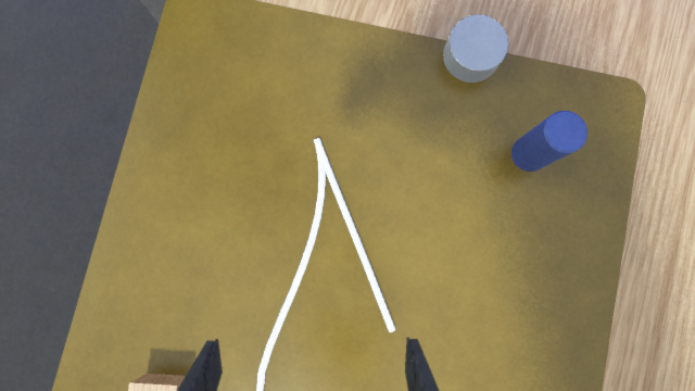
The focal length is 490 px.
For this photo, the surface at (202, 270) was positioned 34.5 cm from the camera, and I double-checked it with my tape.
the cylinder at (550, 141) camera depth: 29.1 cm
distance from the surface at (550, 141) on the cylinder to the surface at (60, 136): 69.7 cm
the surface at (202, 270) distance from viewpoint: 34.5 cm
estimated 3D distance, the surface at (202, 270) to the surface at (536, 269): 23.4 cm
